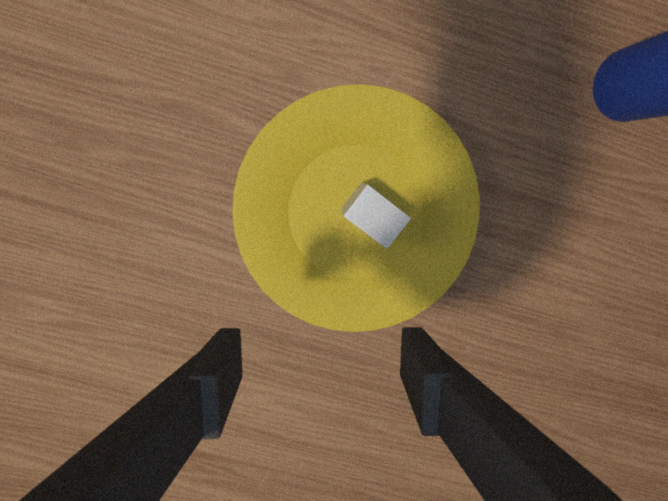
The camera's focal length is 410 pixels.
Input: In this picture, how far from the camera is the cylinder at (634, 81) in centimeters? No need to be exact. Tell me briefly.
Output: It's roughly 24 centimeters from the lens.
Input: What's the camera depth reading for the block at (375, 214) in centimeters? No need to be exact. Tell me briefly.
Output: Looks like 25 centimeters.
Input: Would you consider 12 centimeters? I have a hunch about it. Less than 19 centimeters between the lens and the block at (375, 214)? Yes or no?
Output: no
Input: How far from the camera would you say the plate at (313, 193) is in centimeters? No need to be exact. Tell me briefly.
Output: I'd say 28 centimeters.
